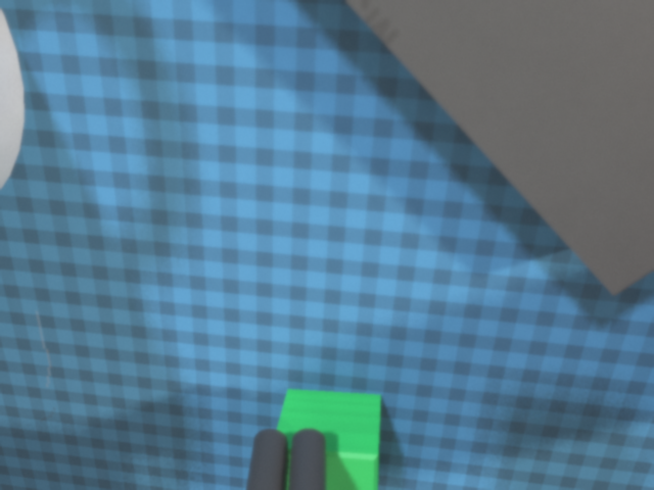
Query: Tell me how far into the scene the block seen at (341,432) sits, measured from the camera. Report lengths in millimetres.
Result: 137 millimetres from the camera.
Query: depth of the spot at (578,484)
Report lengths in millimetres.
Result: I'd say 155 millimetres.
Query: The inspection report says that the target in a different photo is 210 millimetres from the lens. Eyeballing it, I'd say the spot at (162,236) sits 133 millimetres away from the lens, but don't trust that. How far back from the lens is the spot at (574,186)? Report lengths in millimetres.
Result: Close to 97 millimetres.
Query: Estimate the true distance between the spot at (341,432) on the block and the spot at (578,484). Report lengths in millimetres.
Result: Just about 71 millimetres.
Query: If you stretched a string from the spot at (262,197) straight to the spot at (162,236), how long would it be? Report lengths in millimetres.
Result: Just about 28 millimetres.
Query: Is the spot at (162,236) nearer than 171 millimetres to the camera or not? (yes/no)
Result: yes
